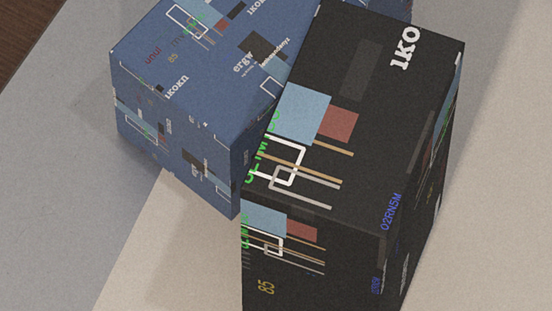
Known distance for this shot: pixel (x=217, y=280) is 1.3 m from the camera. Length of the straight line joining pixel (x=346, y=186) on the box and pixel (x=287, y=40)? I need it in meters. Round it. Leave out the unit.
0.15
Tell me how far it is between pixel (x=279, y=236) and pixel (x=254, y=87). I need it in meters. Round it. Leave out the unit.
0.11
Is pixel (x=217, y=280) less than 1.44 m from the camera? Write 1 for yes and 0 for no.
1
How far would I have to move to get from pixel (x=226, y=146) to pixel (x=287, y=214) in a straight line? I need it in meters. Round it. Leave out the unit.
0.11
